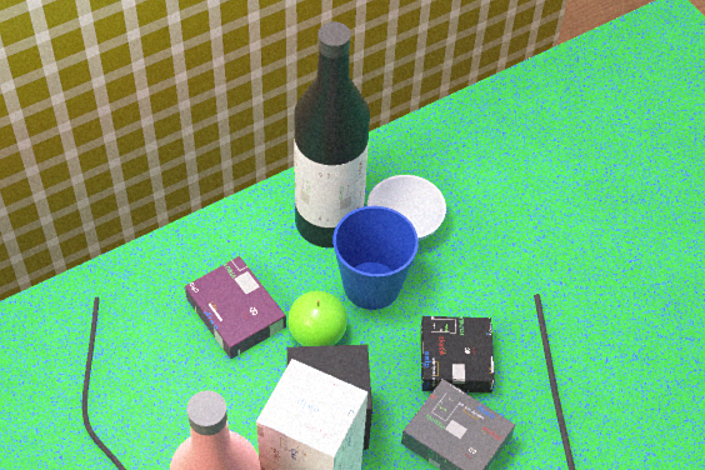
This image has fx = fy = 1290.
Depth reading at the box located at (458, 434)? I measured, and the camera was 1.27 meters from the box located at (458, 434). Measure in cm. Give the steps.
Depth = 127.0 cm (your figure)
Answer: 127.0 cm
